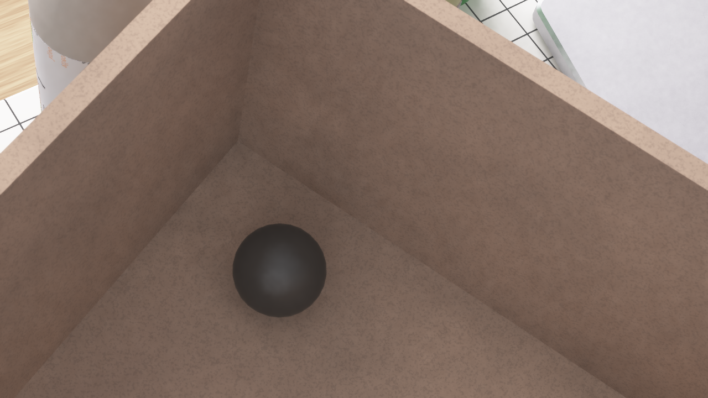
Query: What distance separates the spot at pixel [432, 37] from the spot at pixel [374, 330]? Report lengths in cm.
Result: 16.7
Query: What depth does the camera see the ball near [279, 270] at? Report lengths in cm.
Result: 53.5
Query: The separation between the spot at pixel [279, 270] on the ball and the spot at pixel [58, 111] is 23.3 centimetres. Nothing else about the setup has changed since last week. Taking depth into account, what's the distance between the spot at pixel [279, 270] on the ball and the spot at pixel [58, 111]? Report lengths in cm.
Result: 23.3
